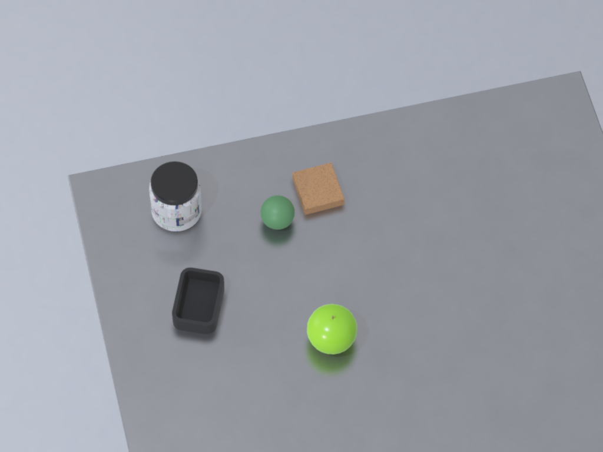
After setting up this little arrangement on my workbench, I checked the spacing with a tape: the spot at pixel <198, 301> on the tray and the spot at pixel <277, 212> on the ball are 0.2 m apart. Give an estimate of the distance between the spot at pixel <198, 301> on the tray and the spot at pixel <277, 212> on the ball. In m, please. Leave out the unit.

0.2

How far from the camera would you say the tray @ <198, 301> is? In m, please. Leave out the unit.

3.58

